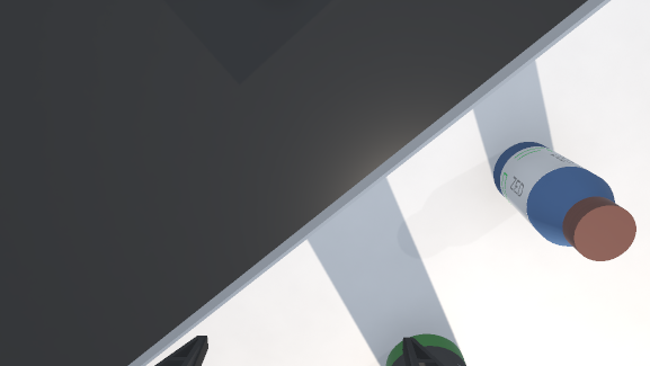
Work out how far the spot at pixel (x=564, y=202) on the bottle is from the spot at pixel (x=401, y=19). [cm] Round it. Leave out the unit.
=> 99
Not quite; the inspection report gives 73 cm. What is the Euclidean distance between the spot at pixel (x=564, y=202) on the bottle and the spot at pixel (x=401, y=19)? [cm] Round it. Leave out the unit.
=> 73
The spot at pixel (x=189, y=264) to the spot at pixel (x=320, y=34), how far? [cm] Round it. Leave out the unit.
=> 55
